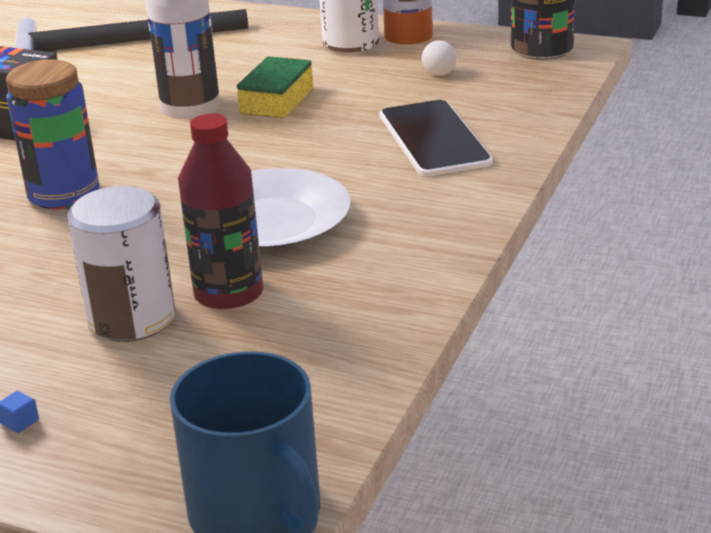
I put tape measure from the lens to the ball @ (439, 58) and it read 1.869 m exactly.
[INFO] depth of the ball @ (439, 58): 1.869 m.
